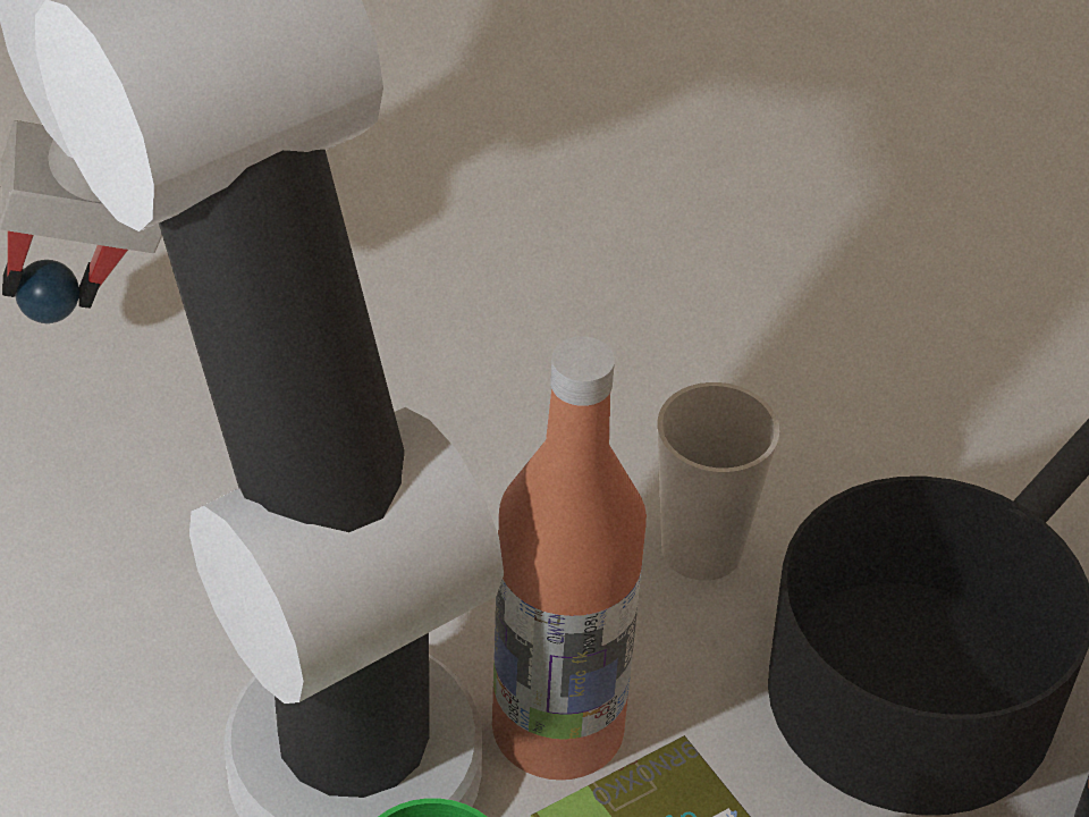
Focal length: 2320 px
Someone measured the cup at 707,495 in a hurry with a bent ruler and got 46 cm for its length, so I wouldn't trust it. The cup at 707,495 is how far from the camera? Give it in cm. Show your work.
Real span ≈ 12.1 cm
Opposite edges: (716, 382), (723, 576)
Apparent span = √((723 − 716)² + (576 − 382)²) = 194 px
Depth = focal length × real span / apparent span = 2320 × 12.1 / 194 = 144.7 cm
